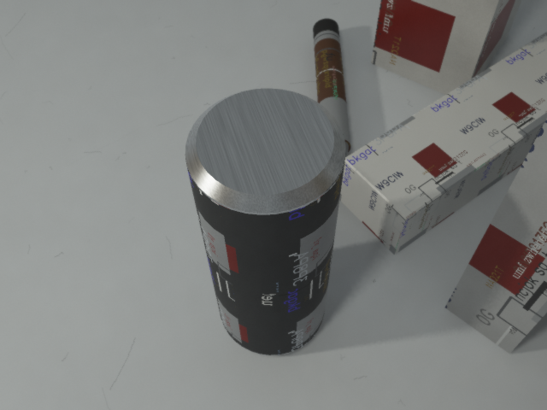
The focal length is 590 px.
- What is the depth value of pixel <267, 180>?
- Approximately 0.183m.
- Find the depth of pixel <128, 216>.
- The camera is 0.337m from pixel <128, 216>.
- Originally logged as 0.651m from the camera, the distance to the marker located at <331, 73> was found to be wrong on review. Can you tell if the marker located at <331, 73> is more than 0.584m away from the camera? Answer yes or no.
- no
